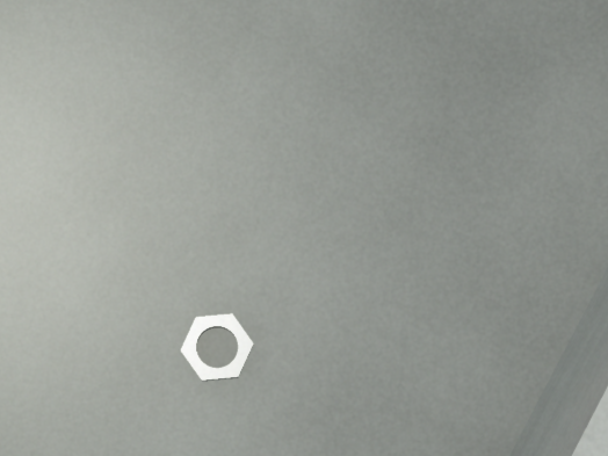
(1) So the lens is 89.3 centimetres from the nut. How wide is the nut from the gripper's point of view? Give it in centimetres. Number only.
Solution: 1.4
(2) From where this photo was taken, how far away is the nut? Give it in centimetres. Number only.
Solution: 89.3
